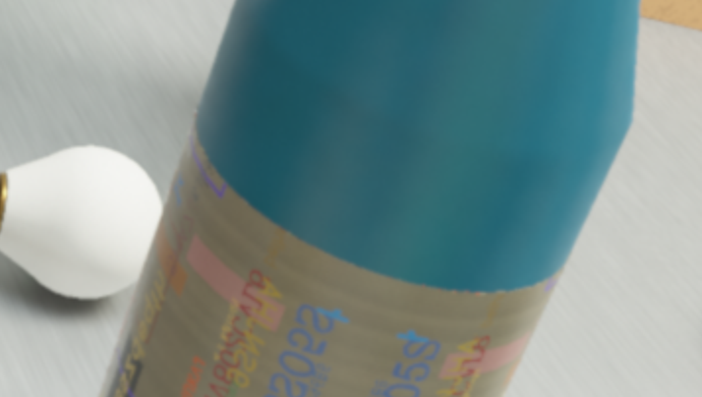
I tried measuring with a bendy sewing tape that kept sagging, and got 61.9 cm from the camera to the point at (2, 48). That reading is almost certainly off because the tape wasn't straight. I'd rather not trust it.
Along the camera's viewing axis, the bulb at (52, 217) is 40 cm out.
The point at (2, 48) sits 51.4 cm from the camera.
